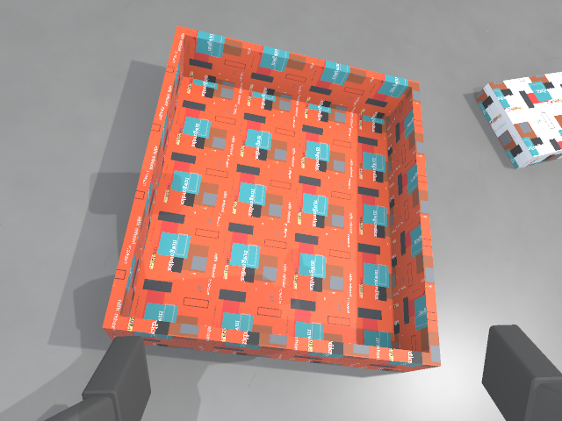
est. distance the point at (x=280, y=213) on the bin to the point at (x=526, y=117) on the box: 29 centimeters
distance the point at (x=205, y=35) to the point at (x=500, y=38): 39 centimeters
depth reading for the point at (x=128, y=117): 39 centimeters
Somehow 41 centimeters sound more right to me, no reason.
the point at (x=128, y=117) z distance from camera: 39 centimeters
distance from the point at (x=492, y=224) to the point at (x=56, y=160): 40 centimeters
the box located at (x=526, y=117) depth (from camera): 47 centimeters
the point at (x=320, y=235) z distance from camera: 38 centimeters
